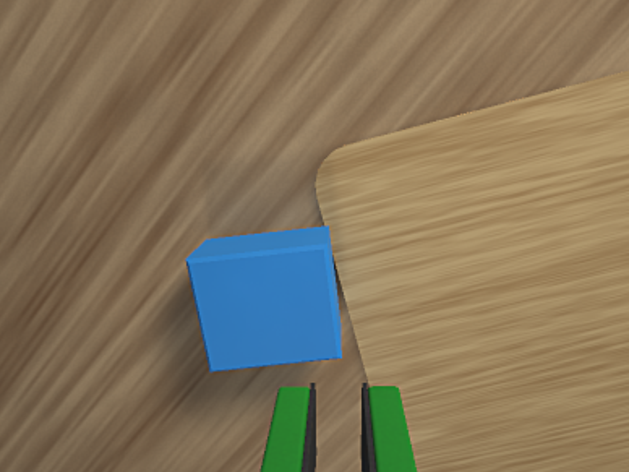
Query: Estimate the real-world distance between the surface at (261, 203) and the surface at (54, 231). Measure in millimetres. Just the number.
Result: 80
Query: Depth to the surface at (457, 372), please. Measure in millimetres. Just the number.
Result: 172
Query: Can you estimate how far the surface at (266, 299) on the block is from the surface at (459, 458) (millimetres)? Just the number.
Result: 120
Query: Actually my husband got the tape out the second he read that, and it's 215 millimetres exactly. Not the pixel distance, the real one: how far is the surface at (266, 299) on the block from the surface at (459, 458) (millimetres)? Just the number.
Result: 215
